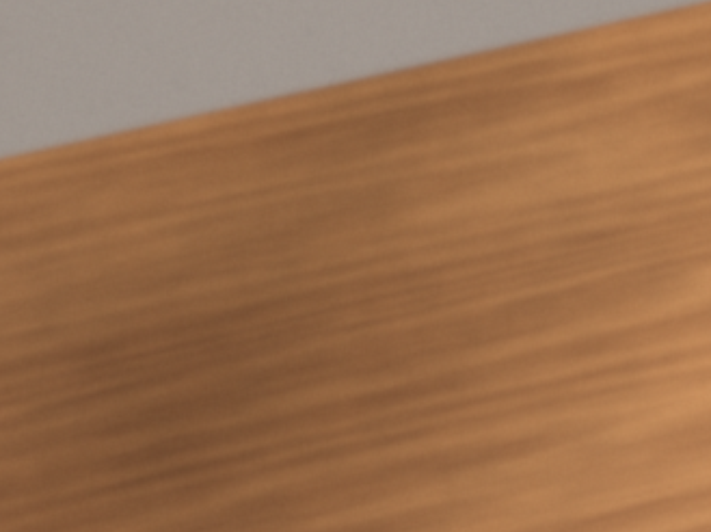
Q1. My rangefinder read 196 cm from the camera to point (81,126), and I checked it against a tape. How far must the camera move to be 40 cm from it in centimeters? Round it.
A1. That comes to 156 cm.

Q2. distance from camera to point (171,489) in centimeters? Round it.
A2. That's 95 cm.

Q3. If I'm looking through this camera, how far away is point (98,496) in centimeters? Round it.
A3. Depth: 95 cm.

